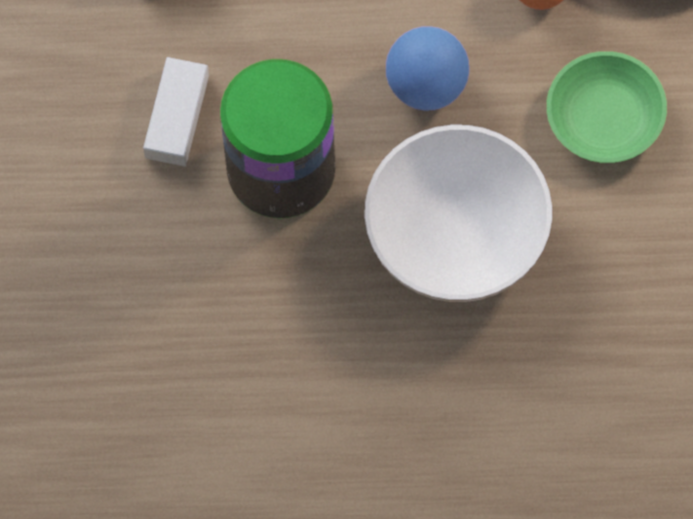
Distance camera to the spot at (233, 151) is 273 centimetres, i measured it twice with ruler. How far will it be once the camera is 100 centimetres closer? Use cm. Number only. 173
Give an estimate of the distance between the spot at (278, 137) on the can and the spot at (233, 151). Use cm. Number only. 3
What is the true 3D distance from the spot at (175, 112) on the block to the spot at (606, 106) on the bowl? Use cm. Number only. 29
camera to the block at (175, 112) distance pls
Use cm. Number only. 282
